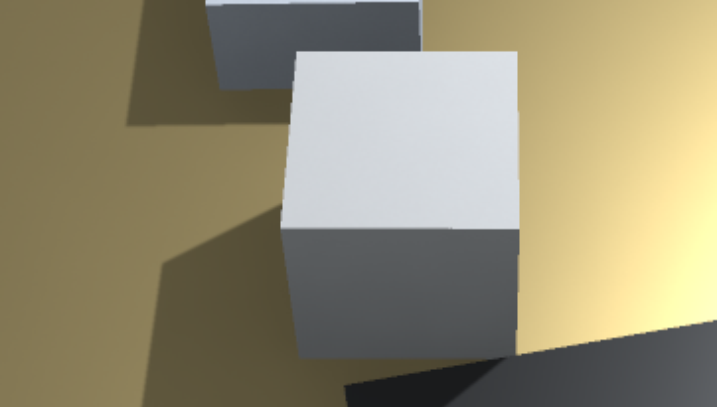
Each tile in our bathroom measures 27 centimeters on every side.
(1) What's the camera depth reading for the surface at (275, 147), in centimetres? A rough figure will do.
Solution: The surface at (275, 147) sits about 32 centimeters away.
